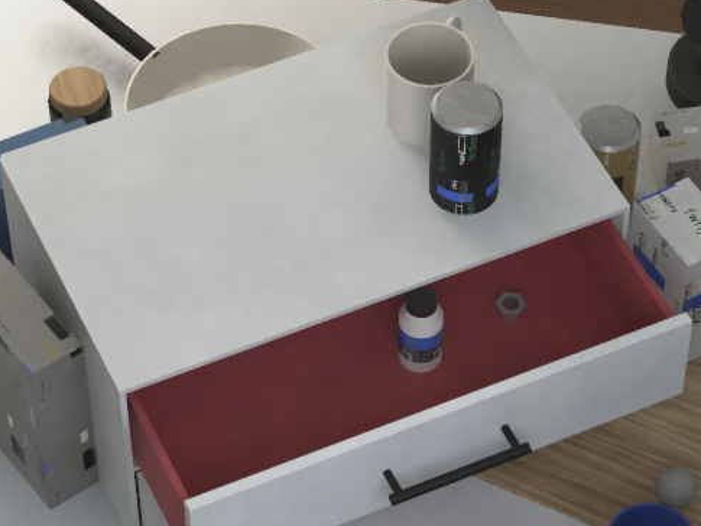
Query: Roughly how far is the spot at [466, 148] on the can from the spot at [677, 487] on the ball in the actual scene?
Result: 0.41 m
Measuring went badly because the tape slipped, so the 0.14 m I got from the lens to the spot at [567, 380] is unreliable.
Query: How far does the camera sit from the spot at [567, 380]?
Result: 2.68 m
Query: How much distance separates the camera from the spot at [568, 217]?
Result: 2.77 m
